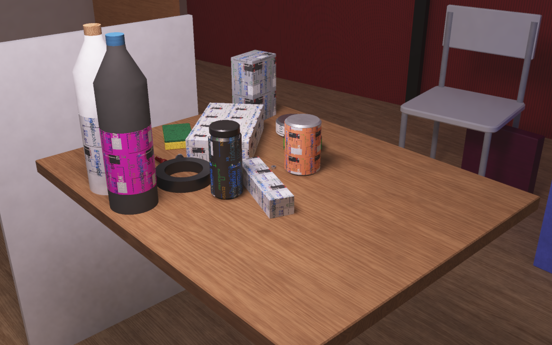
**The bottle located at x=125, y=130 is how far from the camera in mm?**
about 976 mm

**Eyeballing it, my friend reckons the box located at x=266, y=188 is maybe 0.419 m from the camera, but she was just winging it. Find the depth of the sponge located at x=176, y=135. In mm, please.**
about 1319 mm

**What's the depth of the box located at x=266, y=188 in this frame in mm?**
about 1053 mm

